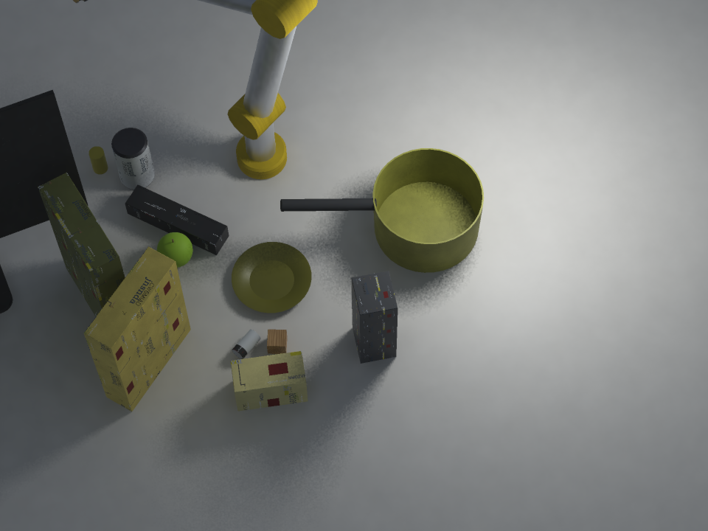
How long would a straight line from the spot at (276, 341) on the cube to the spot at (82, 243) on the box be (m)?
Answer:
0.41
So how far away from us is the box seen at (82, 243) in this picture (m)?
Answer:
2.74
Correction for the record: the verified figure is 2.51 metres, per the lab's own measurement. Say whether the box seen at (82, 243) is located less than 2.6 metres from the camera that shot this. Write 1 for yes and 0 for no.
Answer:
1
